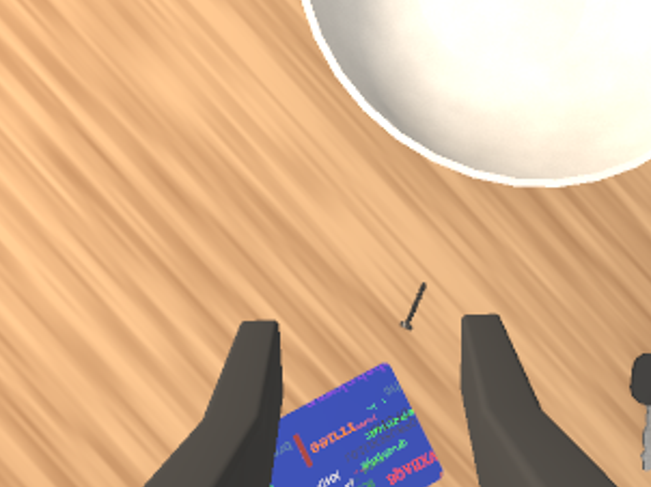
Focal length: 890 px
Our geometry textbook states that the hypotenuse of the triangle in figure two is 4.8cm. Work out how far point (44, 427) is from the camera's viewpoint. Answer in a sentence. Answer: The depth of point (44, 427) is 37.2cm.
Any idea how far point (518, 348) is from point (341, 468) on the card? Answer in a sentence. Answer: The Euclidean distance from point (341, 468) on the card to point (518, 348) measures 9cm.
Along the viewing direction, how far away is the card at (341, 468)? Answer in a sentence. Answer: Seen from the camera, the card at (341, 468) lies at a depth of 37.9cm.
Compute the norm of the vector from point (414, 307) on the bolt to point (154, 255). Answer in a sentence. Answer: The Euclidean distance from point (414, 307) on the bolt to point (154, 255) measures 11.1cm.
